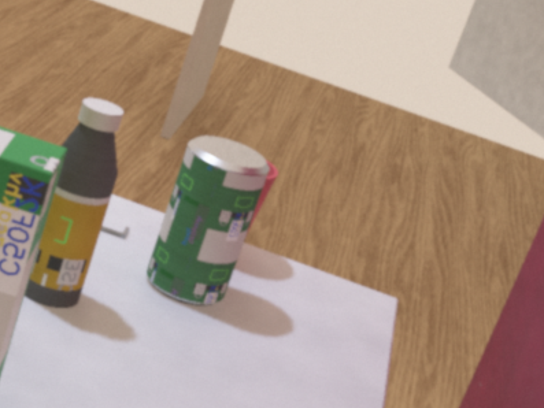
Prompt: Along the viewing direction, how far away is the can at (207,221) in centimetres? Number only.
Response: 106

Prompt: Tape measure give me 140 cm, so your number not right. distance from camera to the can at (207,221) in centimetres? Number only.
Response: 140

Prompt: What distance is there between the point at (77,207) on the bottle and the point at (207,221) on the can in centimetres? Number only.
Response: 16.1

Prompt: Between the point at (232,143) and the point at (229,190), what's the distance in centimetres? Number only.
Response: 7.7

